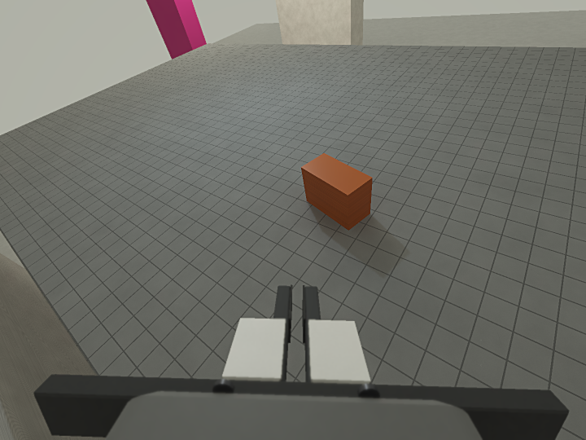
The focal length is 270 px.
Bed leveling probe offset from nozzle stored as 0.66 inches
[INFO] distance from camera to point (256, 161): 21.7 inches.
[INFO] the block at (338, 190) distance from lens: 13.7 inches.
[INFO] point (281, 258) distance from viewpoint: 14.6 inches.
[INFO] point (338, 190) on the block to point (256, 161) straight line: 10 inches.
